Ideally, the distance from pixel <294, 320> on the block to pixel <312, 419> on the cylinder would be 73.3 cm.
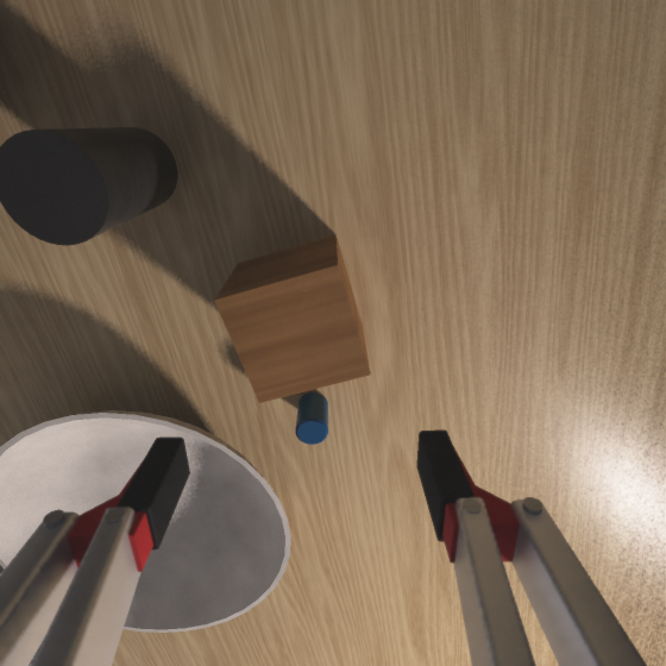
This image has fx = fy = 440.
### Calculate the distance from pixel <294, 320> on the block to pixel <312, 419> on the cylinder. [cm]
7.1

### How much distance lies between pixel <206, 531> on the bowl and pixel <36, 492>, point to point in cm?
10.3

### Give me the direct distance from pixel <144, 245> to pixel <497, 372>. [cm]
19.7

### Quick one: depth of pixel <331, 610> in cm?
33.5

